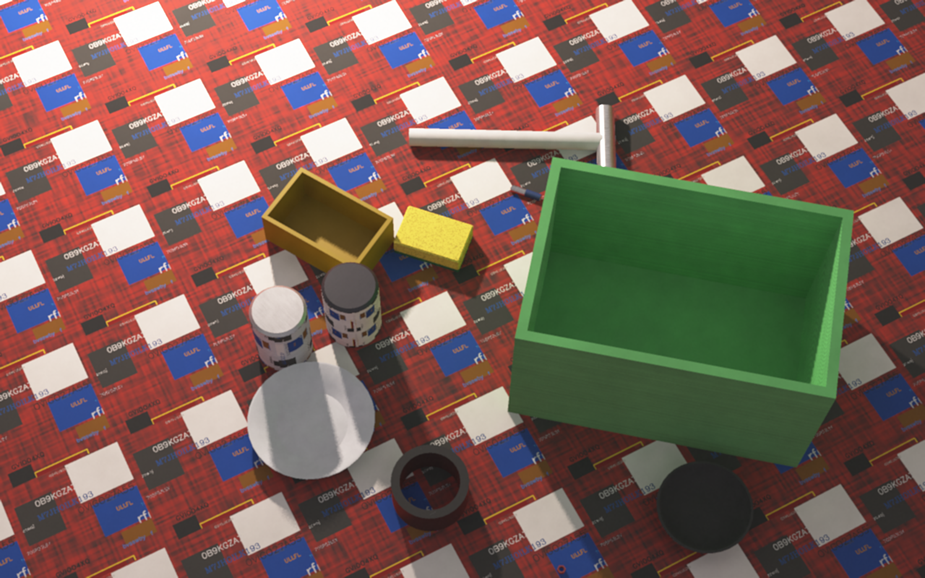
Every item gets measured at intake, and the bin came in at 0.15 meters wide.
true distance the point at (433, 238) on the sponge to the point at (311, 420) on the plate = 0.41 meters
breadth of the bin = 0.15 meters
